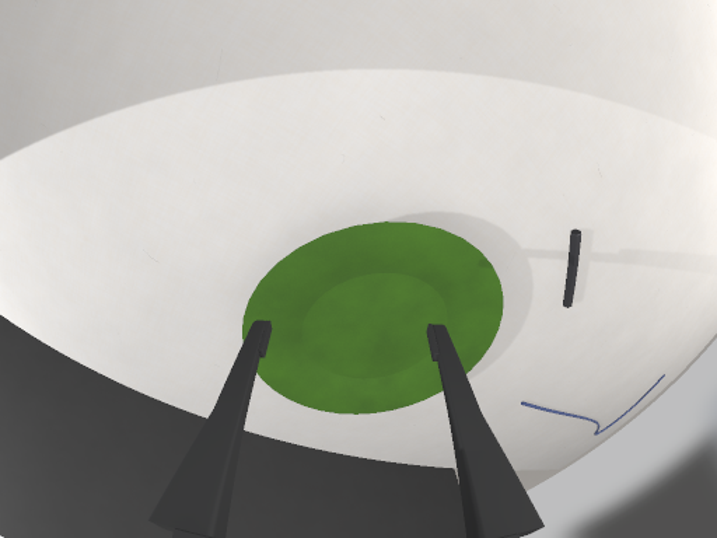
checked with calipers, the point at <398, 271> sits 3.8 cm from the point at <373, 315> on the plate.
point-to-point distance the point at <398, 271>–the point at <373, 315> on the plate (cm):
3.8
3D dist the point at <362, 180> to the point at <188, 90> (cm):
10
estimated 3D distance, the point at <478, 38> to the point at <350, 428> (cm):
33
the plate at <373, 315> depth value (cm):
21.7
